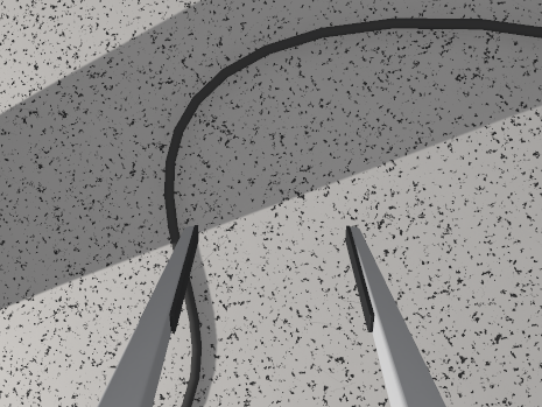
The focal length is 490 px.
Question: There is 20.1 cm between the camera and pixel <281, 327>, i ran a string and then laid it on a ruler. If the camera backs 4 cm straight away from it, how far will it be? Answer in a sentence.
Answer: That comes to 24.1 cm.

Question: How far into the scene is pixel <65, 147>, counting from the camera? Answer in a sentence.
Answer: Measured from the camera, pixel <65, 147> is 21.1 cm away.

